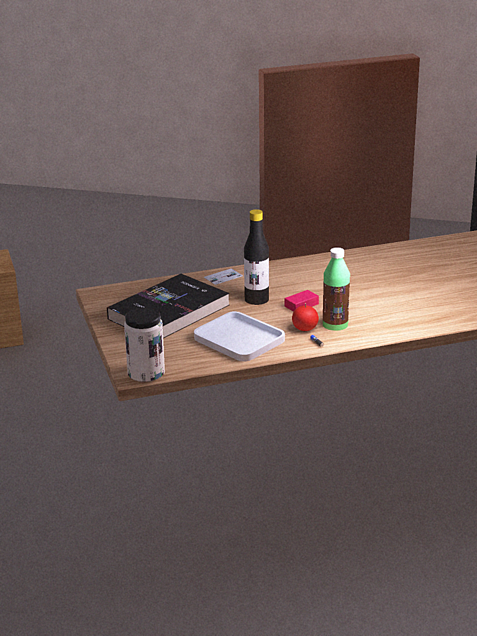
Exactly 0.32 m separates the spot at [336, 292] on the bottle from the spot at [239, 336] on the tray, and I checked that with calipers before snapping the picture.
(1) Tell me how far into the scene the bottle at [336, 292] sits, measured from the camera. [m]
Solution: The depth is 3.45 m.
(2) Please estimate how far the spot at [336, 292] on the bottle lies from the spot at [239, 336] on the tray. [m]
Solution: It comes to 0.32 m.
